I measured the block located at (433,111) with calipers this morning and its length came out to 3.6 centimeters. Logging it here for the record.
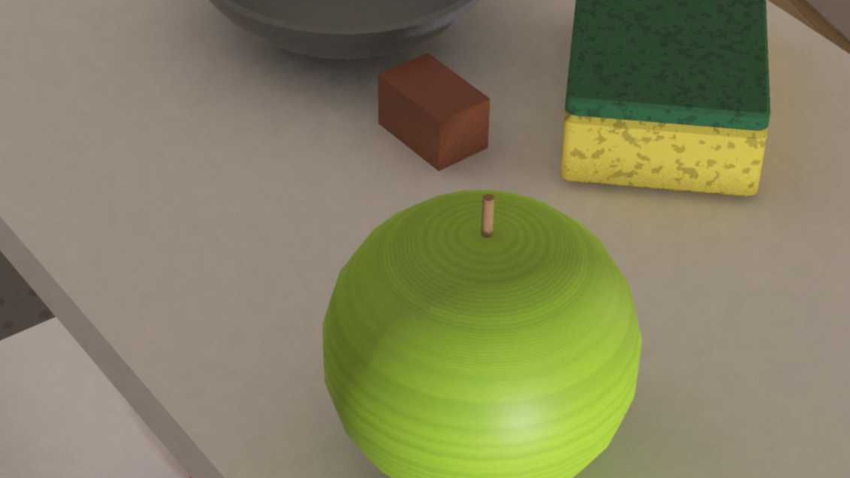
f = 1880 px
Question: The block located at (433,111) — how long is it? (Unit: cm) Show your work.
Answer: Real span = 3.6 cm (as stated)
Answer: 3.6 cm
